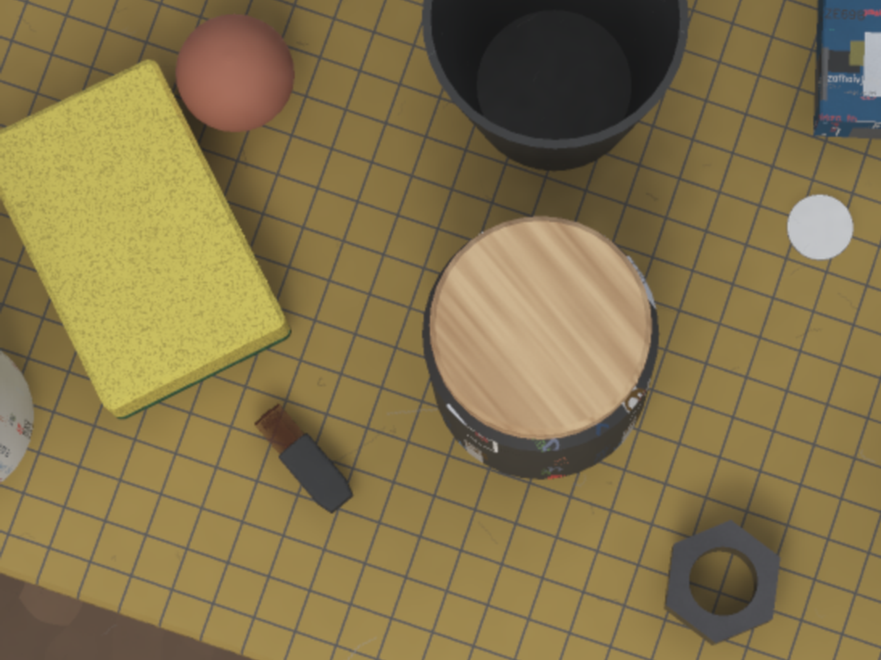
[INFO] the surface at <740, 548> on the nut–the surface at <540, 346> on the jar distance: 5 in
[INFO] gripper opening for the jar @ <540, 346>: 3 in
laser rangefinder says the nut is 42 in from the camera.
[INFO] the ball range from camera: 42 in
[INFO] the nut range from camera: 42 in
